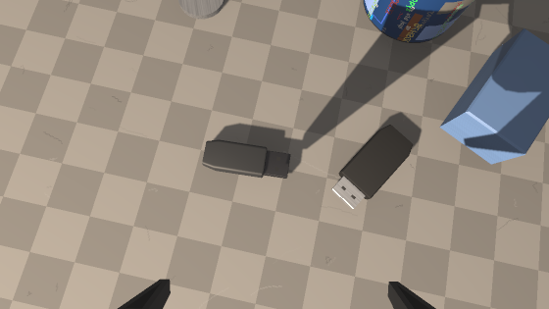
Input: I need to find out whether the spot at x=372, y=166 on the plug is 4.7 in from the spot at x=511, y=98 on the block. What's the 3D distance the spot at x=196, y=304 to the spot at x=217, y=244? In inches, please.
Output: 1.1
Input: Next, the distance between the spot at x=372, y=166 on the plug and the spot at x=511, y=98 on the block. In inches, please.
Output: 2.8
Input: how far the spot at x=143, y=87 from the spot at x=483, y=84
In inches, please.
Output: 6.7
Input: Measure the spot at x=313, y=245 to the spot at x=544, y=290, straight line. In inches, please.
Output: 4.5
